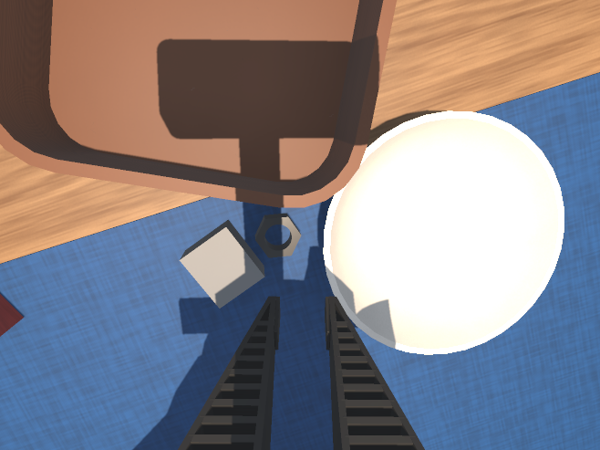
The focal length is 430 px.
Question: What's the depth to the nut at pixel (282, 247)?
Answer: About 209 millimeters

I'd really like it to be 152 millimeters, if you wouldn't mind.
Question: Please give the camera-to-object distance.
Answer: About 209 millimeters

